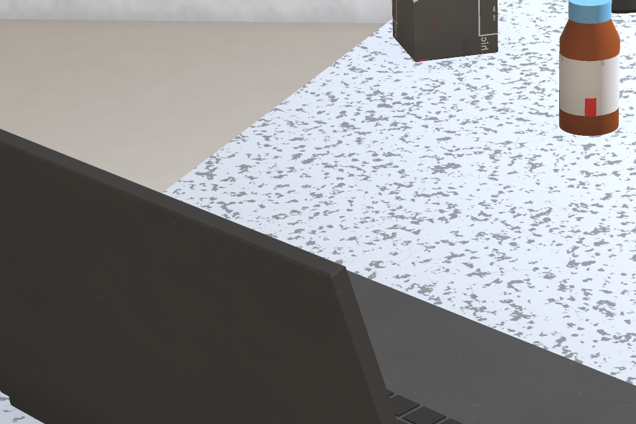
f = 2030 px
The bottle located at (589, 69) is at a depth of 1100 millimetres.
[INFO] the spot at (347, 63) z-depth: 1243 millimetres
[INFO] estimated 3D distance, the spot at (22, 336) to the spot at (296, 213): 261 millimetres
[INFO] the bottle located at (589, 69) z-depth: 1100 millimetres
